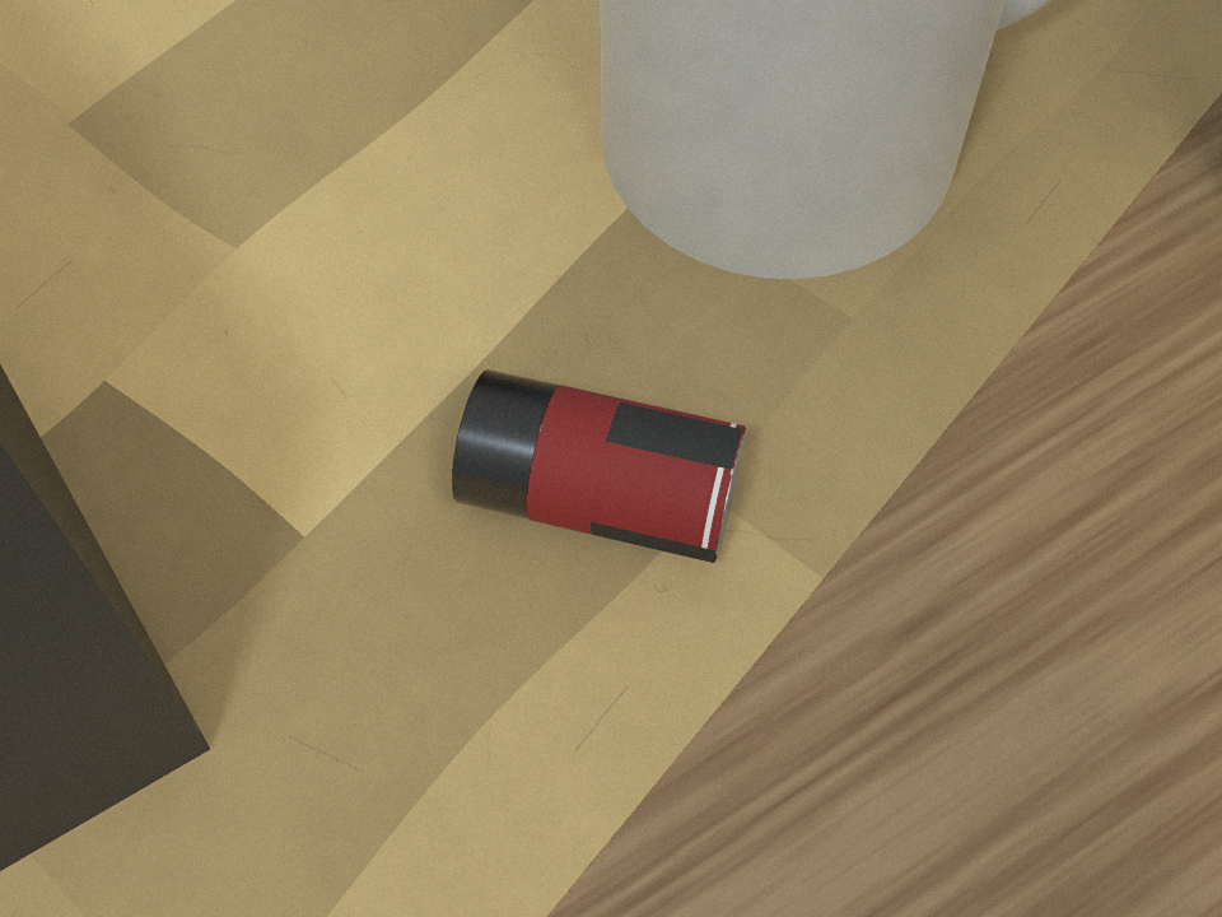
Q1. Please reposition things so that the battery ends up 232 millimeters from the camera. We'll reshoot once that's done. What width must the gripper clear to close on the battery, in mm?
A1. 25 millimeters

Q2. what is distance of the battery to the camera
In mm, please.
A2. 276 millimeters

